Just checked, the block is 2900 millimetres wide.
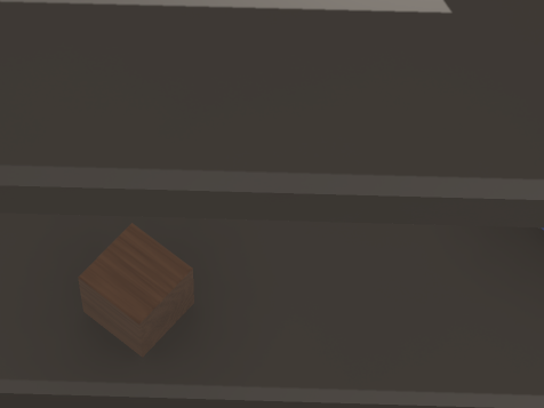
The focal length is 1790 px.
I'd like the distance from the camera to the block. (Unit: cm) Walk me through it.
2900 millimetres can't be right, so I'll go by the picture.
True span ≈ 3.7 cm
Edge pixels: (100, 254), (173, 323)
Apparent span = √((173 - 100)² + (323 - 254)²) = 100 px
Depth = focal length × true span / apparent span = 1790 × 3.7 / 100 = 66.2 cm
